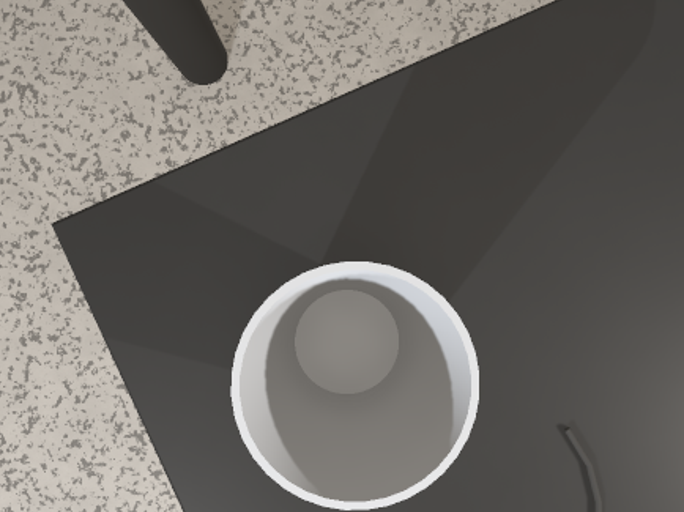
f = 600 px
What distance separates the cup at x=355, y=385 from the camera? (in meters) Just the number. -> 0.321
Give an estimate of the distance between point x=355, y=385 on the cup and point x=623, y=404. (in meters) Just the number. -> 0.149
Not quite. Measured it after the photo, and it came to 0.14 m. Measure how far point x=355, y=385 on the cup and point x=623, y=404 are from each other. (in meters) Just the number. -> 0.14
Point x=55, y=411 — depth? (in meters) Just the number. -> 1.008
